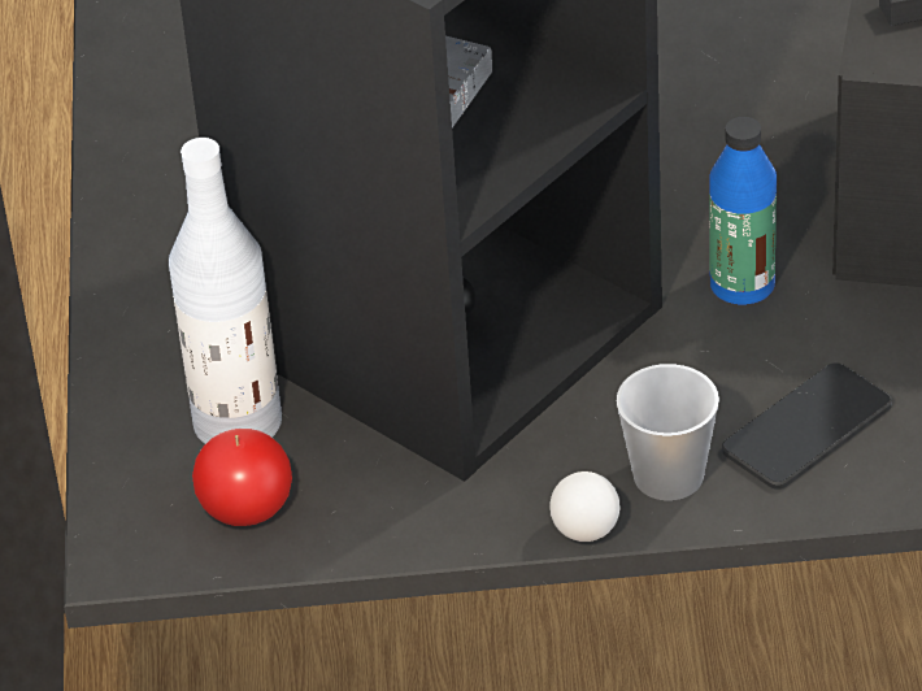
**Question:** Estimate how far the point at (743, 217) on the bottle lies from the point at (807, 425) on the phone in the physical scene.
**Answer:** 0.6 feet

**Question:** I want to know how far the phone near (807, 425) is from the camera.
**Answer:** 9.2 feet

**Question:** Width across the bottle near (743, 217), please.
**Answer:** 0.2 feet

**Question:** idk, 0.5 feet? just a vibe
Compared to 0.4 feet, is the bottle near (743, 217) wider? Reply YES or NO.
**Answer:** NO

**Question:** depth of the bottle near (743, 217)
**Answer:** 9.4 feet

